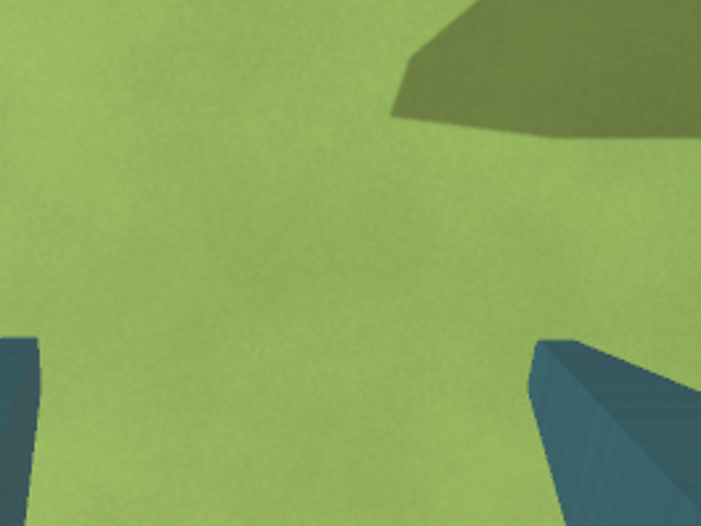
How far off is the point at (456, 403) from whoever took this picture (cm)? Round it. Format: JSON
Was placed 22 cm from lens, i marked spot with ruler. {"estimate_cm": 22}
